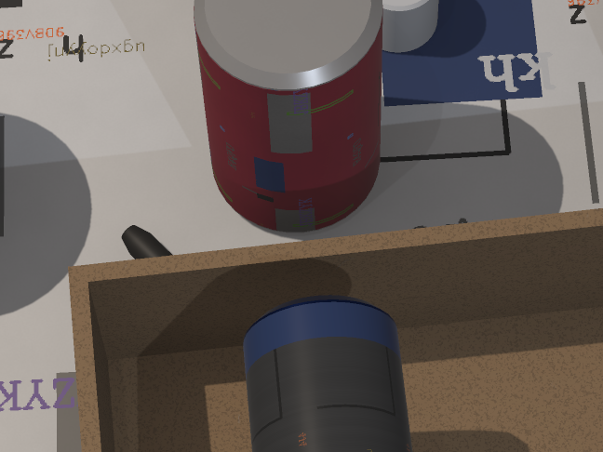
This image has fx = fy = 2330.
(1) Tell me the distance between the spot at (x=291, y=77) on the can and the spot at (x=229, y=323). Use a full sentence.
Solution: A straight line from the spot at (x=291, y=77) on the can to the spot at (x=229, y=323) would be 4.4 inches long.
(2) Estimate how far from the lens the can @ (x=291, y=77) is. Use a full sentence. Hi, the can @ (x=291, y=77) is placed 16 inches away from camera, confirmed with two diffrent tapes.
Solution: Seen from the camera, the can @ (x=291, y=77) lies at a depth of 16 inches.
